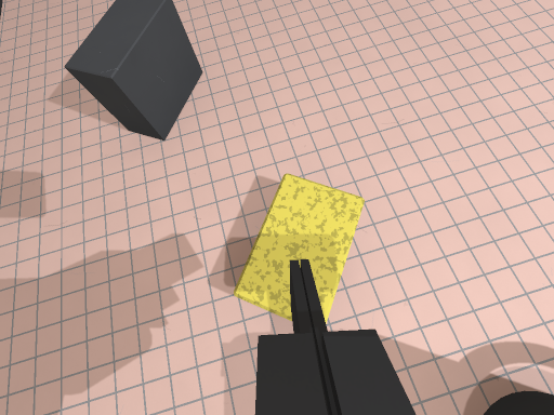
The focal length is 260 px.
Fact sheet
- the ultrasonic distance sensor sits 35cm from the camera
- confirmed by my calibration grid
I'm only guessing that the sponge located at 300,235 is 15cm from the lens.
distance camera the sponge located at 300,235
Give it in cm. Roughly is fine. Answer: 16
